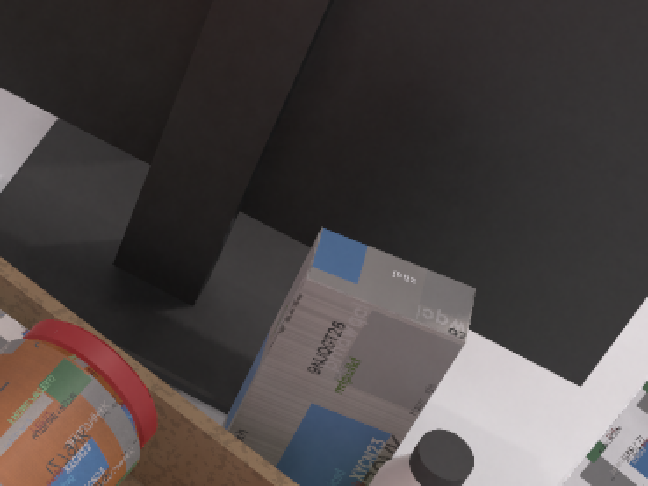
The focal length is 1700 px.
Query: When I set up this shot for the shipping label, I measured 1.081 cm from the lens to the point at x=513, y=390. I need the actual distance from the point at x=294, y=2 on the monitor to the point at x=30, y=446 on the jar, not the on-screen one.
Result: 0.257m.
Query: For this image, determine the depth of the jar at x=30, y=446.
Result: 0.771m.
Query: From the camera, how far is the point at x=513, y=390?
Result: Roughly 1.081m. The 1.081 cm figure must have the wrong number or unit.
